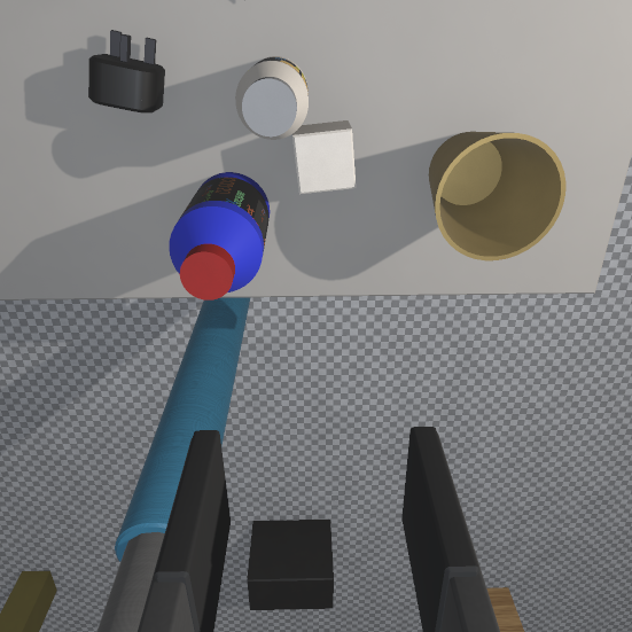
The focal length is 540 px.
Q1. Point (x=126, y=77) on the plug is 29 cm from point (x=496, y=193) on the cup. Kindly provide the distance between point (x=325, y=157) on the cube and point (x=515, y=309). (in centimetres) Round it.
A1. I get 129 cm.

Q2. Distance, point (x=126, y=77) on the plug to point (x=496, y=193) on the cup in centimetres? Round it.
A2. 29 cm, going by the figure you gave.

